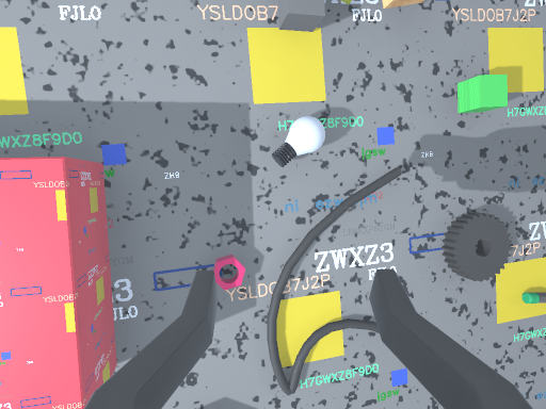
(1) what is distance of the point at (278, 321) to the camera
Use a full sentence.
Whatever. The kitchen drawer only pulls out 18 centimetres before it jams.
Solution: The depth of the point at (278, 321) is 24.5 centimetres.
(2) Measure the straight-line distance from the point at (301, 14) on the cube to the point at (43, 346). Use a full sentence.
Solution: In the real scene, the point at (301, 14) on the cube and the point at (43, 346) are separated by 22.1 centimetres, point to point.
